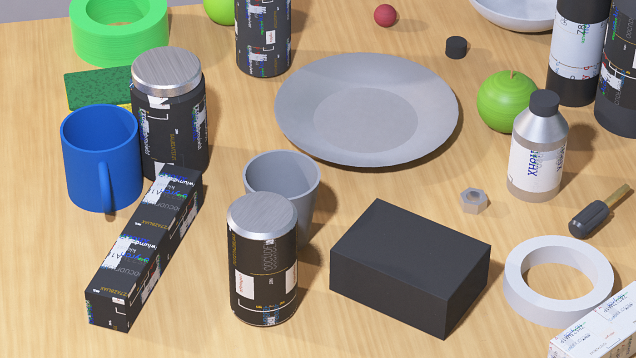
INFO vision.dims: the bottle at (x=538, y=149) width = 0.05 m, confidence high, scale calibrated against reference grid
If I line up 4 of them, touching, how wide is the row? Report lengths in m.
0.2 m

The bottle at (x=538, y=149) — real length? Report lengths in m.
about 0.11 m

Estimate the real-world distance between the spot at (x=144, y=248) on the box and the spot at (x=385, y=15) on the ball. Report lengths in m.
about 0.45 m

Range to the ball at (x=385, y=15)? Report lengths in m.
about 1.63 m

